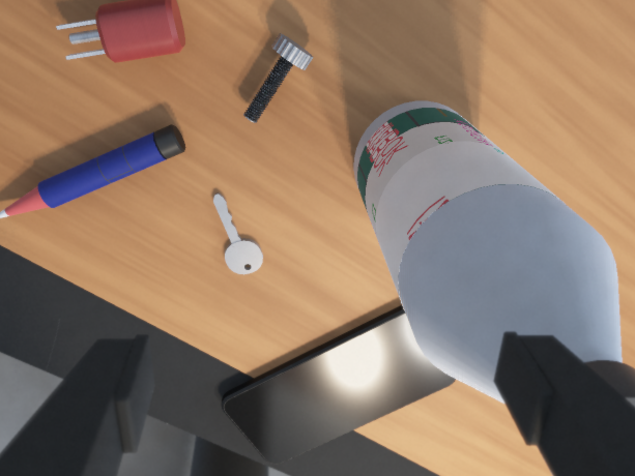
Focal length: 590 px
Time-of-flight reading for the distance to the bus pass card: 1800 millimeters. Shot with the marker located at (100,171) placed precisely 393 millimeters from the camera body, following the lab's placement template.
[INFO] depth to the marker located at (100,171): 393 millimeters.
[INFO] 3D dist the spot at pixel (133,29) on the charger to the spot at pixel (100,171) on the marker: 100 millimeters.
